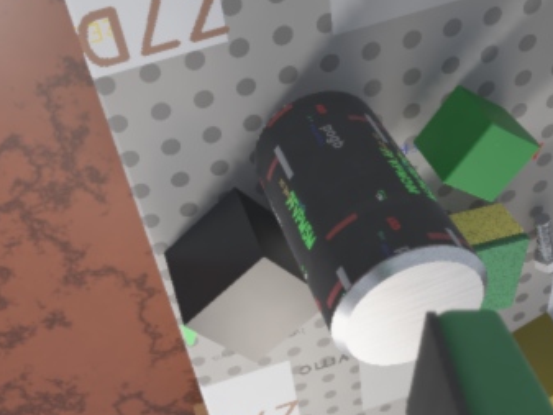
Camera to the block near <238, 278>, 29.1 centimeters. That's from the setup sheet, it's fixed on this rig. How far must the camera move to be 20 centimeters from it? 9.1 centimeters
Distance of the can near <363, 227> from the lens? 24 centimeters
